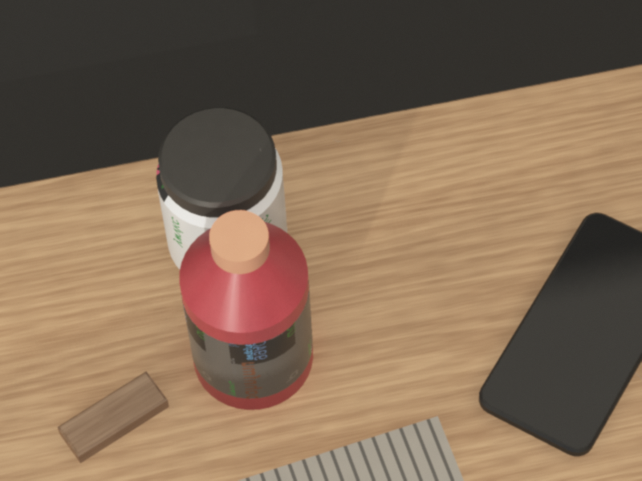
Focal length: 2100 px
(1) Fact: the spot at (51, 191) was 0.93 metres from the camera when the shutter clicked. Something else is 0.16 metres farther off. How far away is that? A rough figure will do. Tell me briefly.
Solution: It works out to 1.09 metres.
